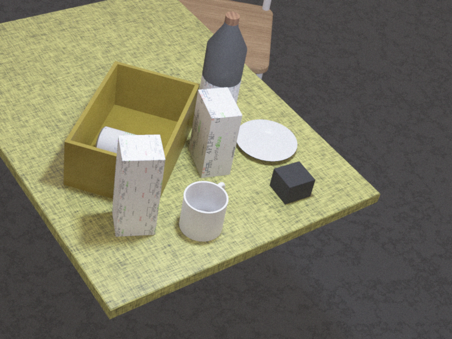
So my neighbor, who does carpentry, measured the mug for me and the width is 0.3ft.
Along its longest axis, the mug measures 0.4ft.
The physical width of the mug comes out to 0.3ft.
